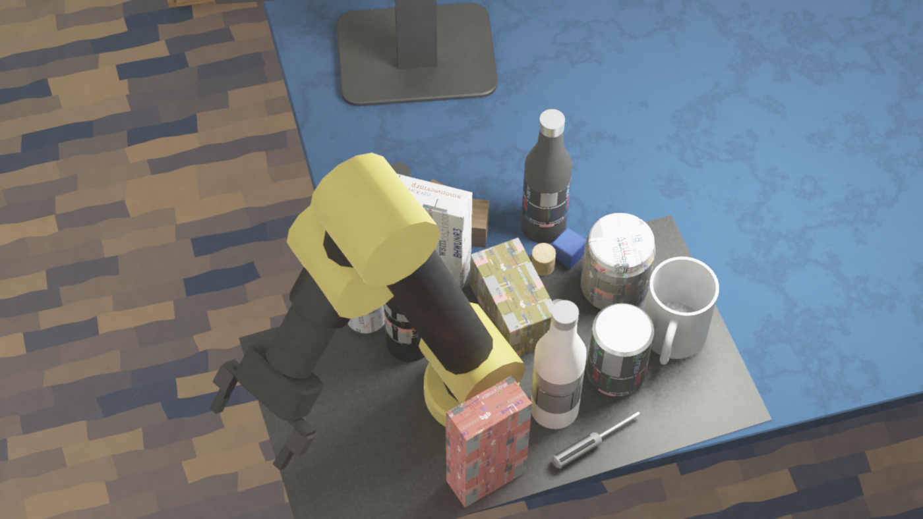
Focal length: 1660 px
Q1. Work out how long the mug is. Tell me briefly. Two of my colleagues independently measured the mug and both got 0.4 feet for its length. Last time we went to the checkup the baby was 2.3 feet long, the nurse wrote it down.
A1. From what you told me, 0.4 feet.

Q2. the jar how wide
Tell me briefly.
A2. 0.3 feet wide.

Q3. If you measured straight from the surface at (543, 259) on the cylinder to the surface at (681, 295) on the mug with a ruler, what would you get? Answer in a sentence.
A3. It comes to 0.6 feet.

